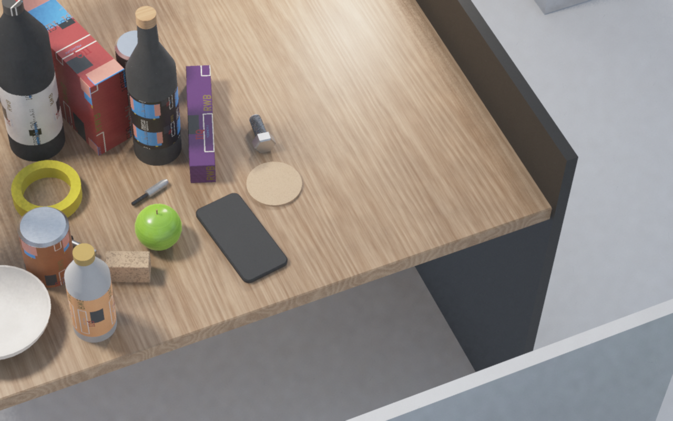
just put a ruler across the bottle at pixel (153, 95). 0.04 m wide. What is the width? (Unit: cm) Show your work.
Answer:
Physical size ≈ 4.0 cm (given)
There's nothing to calculate: the width is 4.0 cm.
